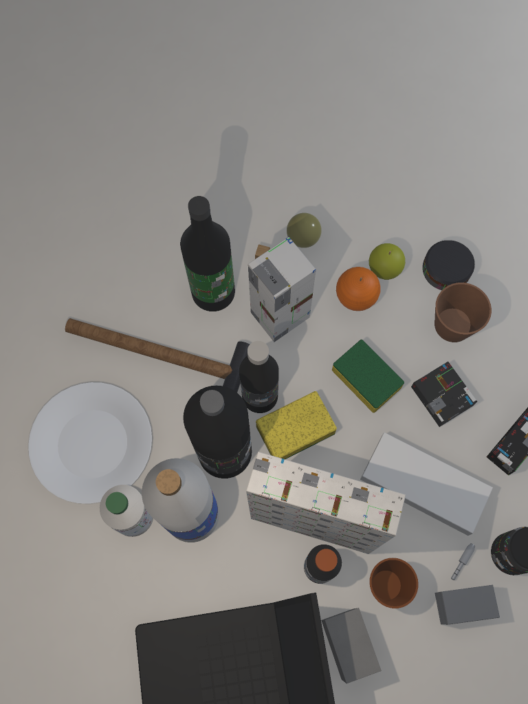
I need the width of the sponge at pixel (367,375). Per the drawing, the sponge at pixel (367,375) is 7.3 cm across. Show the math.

Real size = 7.3 cm (as stated)
Answer: 7.3 cm
